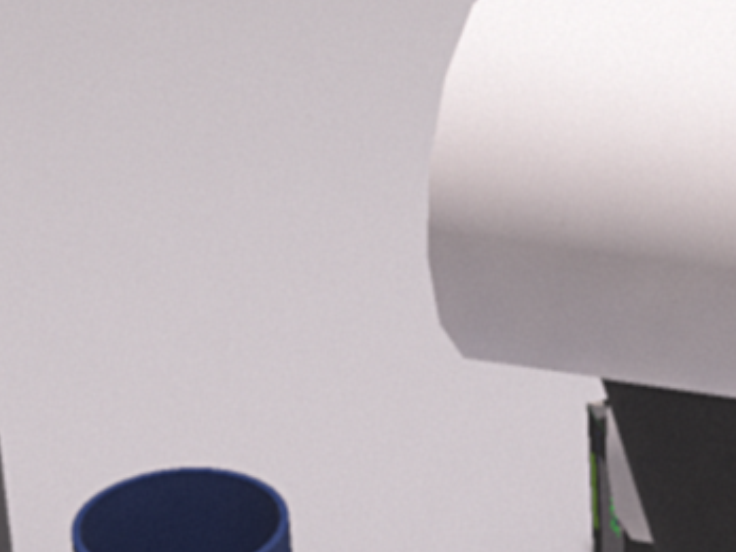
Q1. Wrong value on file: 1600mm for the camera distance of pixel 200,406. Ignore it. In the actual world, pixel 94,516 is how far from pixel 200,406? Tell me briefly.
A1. Roughly 214mm in a straight line.

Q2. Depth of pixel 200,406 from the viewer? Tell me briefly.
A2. 1783mm.

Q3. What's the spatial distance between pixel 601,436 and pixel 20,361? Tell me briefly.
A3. Roughly 319mm in a straight line.

